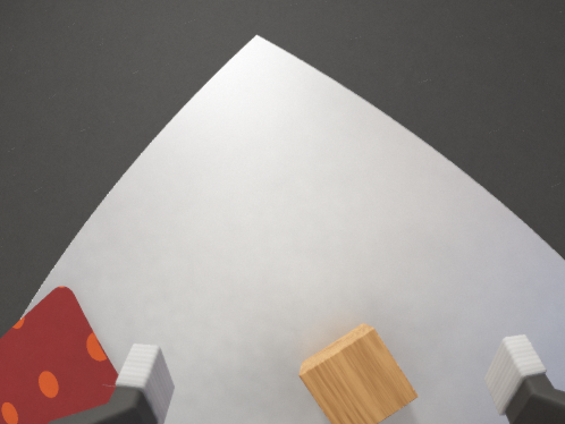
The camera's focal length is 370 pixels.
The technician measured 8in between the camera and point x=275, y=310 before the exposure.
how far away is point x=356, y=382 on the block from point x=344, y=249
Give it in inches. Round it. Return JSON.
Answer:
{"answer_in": 3}
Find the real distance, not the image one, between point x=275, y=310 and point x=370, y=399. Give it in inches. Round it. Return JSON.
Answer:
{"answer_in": 3}
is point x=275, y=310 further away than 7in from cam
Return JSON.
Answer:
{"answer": true}
